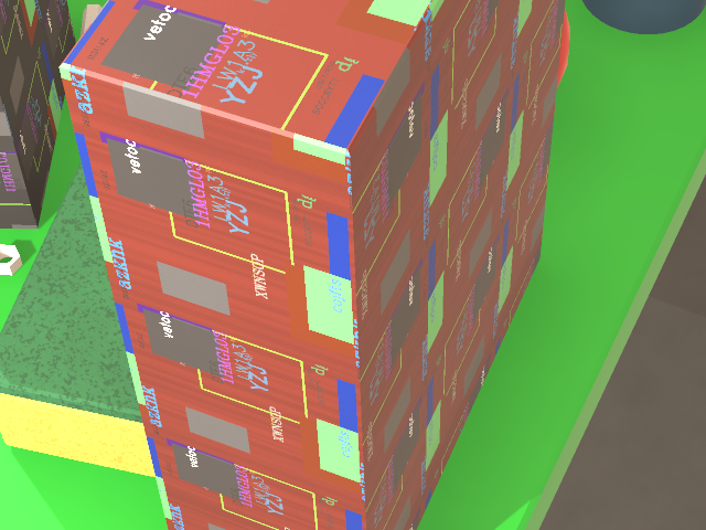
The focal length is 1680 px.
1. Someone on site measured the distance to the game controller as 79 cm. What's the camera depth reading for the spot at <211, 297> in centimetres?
39.4
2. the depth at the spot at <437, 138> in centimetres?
39.5
